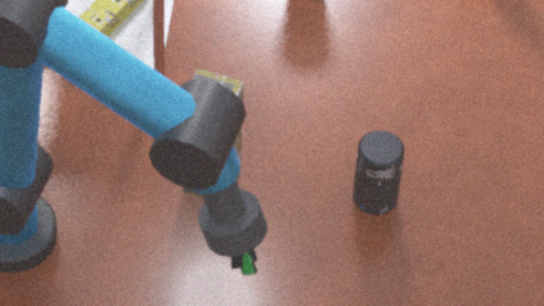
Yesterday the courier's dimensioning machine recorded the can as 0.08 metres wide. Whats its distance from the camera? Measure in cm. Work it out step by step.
True span ≈ 8.0 cm (given)
Endpoints: (355, 169), (401, 175)
Span in pixels = √((401 − 355)² + (175 − 169)²) = 46 px
Focal length ≈ 1830 px
Distance from the camera = focal length × true span / span in pixels = 1830 × 8.0 / 46 = 318.3 cm
